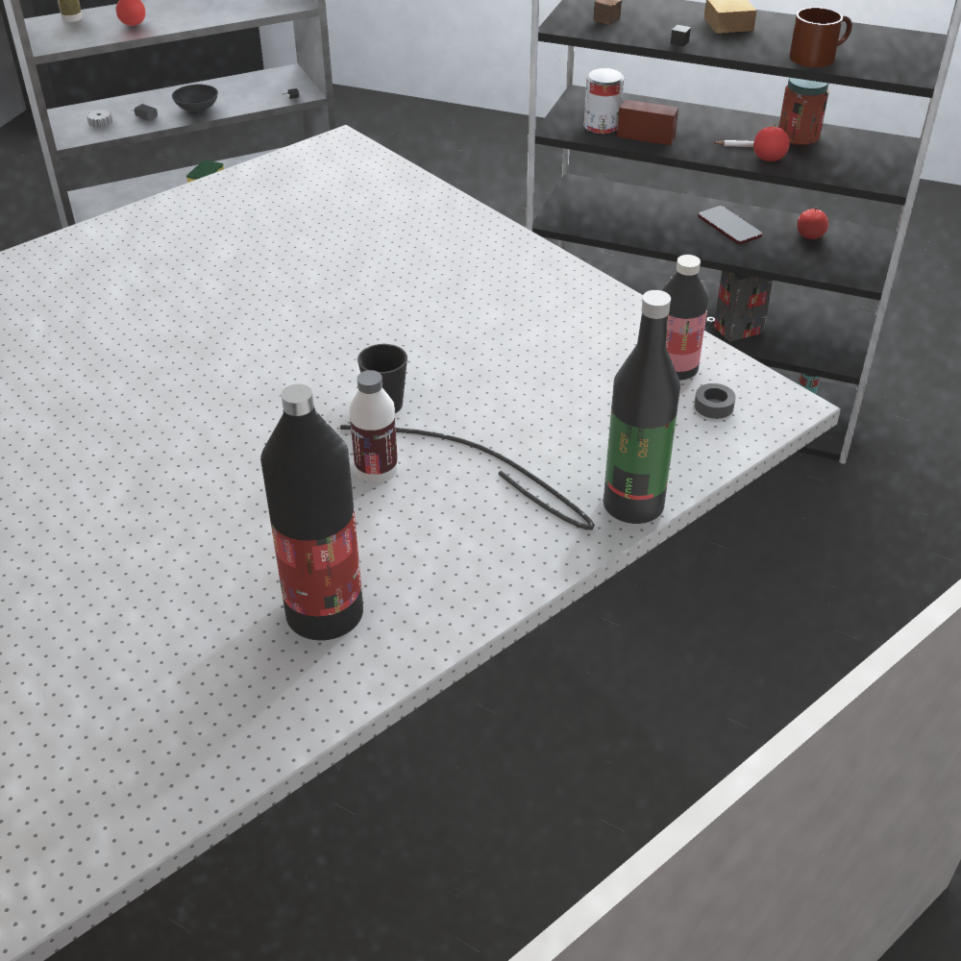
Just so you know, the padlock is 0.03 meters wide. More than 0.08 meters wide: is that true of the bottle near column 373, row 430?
No.
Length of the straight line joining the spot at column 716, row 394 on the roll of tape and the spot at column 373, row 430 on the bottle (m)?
That's roughly 0.49 meters.
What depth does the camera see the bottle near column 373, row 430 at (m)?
It's 1.49 meters away.
